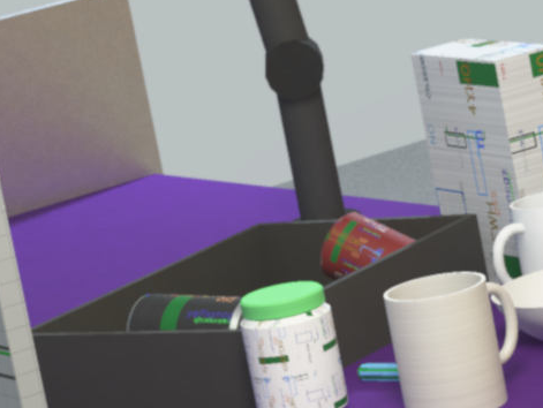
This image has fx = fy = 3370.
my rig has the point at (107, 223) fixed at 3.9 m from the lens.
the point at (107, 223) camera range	3.9 m
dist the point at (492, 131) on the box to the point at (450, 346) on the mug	0.4 m
